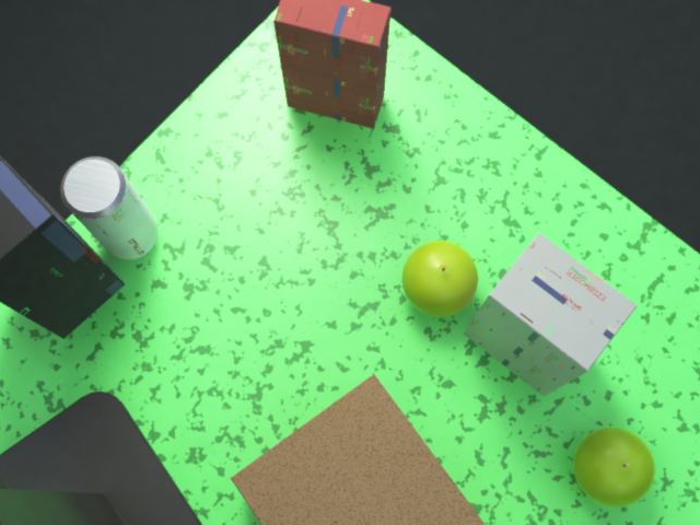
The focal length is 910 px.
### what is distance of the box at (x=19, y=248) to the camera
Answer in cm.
63.3 cm

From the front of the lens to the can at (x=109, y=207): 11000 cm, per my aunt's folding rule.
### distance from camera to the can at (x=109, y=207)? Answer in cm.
About 71.7 cm, going by the photo. Is 11000 cm a typo?

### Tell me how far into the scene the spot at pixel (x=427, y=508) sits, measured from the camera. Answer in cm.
69.5 cm

